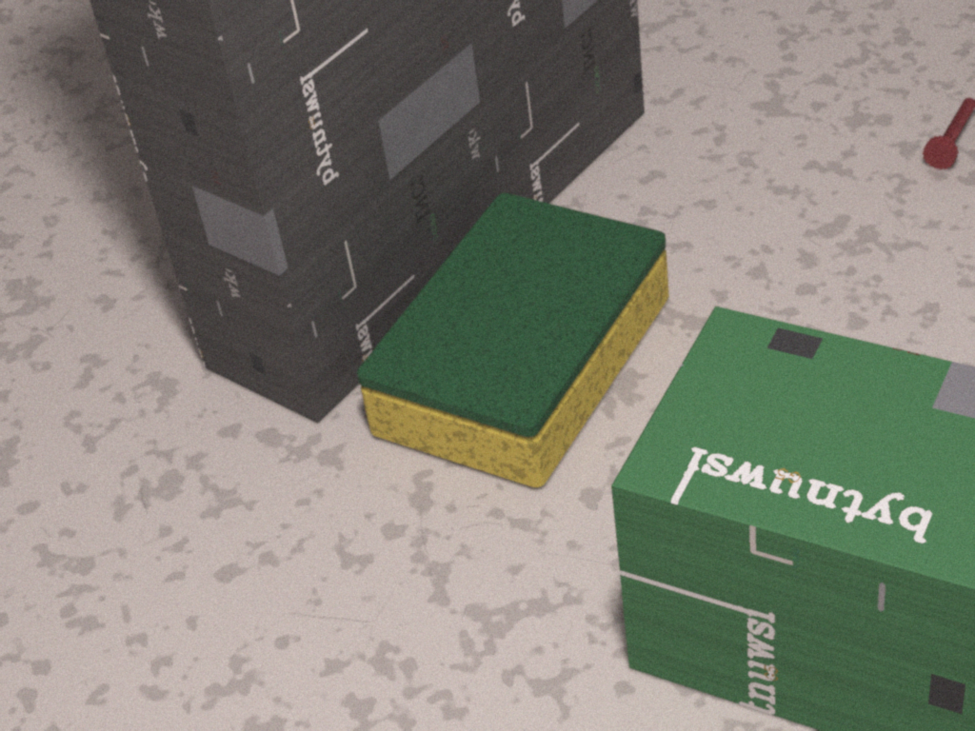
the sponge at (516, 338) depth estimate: 55.3 centimetres
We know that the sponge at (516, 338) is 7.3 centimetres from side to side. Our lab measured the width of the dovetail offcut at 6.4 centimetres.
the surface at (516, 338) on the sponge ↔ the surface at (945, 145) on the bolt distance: 19.6 centimetres
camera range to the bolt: 66.3 centimetres
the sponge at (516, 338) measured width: 7.3 centimetres
